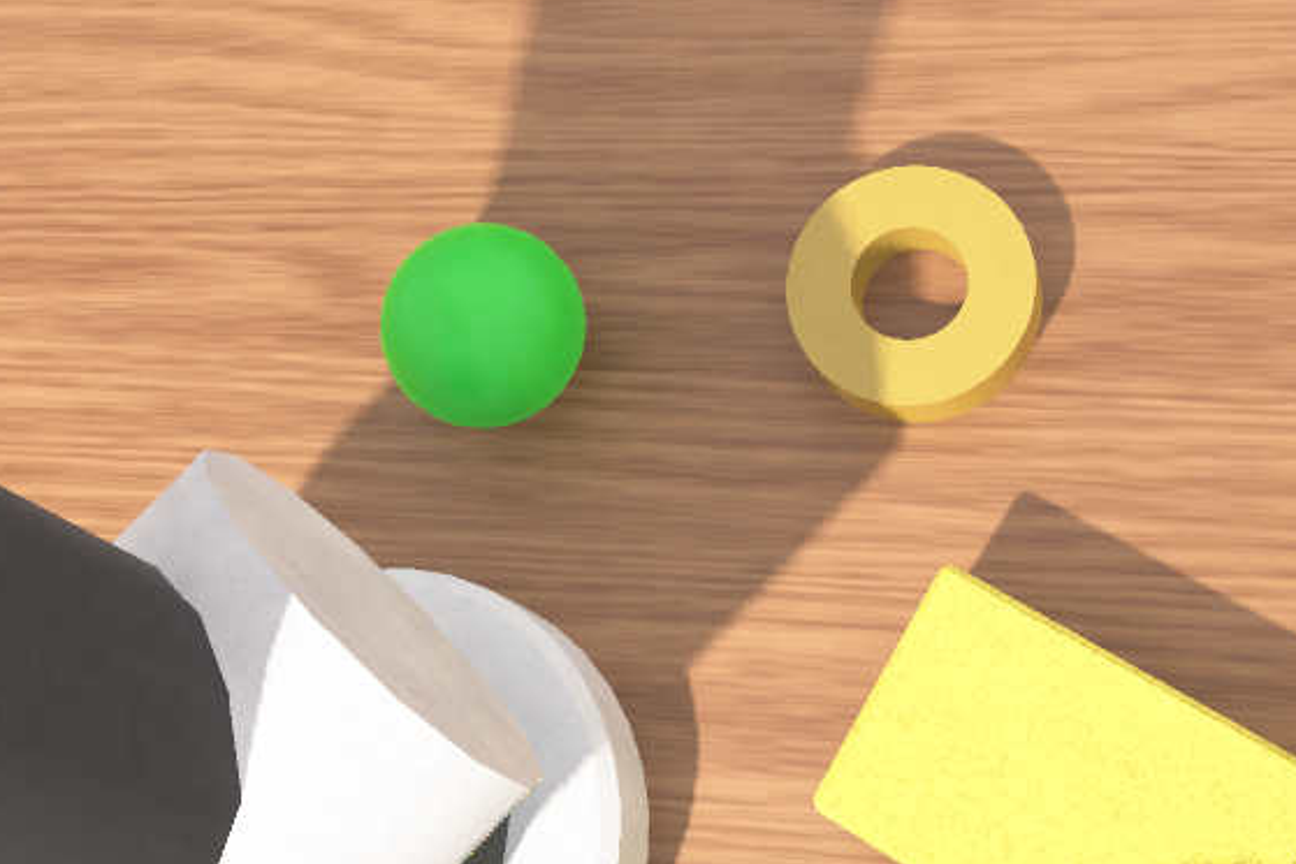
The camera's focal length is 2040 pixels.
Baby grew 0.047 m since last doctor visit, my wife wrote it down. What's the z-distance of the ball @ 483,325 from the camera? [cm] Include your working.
Actual size ~ 5.4 cm
Endpoints: (381, 325), (583, 325)
Size in pixels = 583 - 381 = 202 px
Depth = focal length * actual size / size in pixels = 2040 * 5.4 / 202 = 54.5 cm
